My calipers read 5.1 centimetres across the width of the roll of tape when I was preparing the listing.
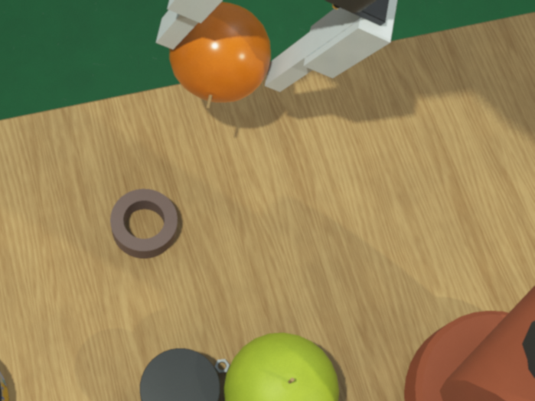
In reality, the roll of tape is 5.1 centimetres wide.
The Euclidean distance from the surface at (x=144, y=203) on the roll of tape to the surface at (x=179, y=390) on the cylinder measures 15.4 centimetres.
